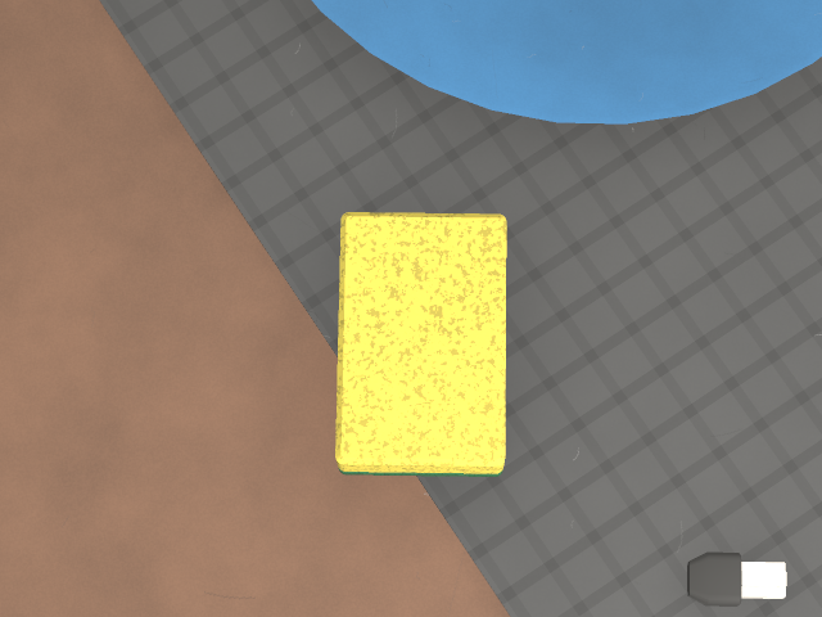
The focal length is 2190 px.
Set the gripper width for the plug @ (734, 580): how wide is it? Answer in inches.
0.7 inches

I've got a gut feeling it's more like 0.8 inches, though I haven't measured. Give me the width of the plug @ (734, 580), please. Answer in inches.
0.7 inches

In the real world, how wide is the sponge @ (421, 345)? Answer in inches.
2.2 inches

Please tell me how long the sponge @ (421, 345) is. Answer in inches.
3.5 inches

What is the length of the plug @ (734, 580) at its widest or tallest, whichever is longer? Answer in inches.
1.3 inches

